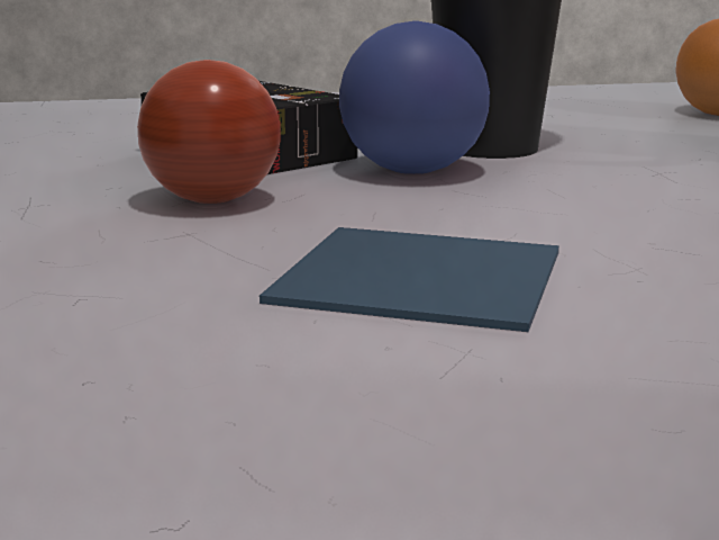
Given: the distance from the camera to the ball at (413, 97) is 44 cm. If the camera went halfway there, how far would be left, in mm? 220 millimeters.
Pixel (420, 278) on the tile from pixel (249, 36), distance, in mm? 2808 millimeters.
